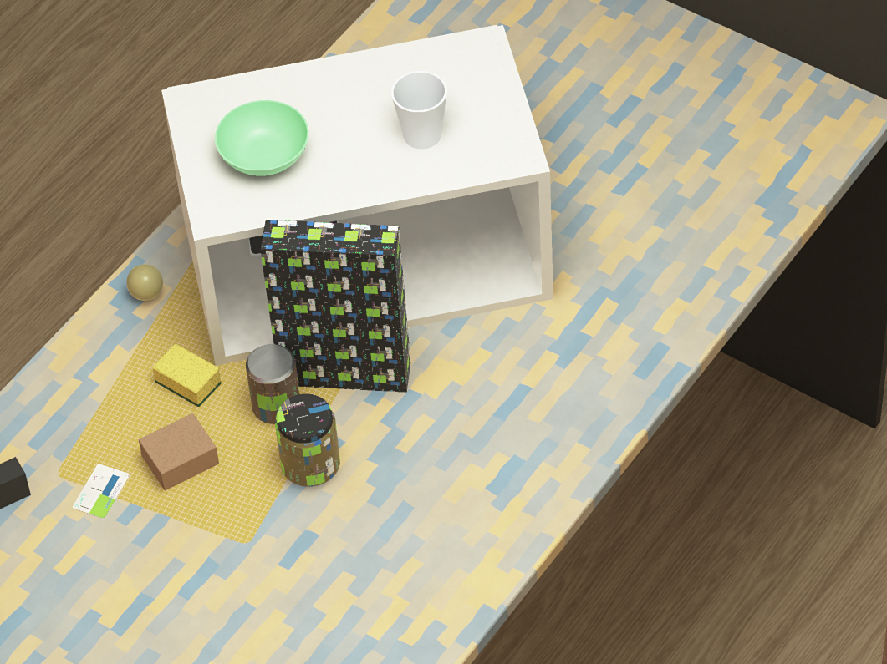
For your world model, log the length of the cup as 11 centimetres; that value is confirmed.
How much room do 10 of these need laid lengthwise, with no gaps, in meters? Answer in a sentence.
It works out to 1.1 m.

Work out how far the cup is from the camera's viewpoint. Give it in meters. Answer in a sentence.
It's 4.48 m away.

